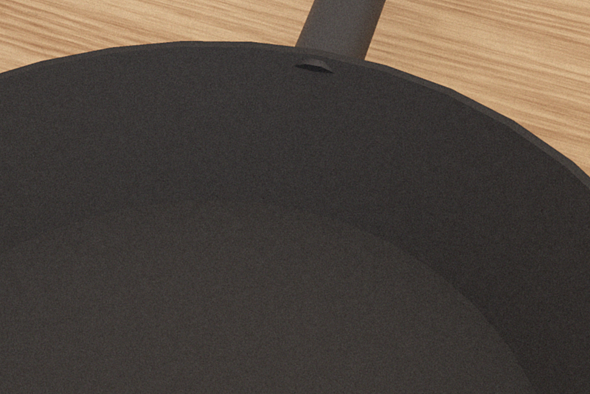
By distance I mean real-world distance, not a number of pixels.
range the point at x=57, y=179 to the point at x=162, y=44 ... 0.051 metres
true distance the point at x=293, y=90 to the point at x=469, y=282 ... 0.077 metres
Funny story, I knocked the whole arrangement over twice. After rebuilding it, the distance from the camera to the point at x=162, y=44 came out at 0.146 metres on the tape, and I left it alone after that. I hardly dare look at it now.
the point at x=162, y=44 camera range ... 0.146 metres
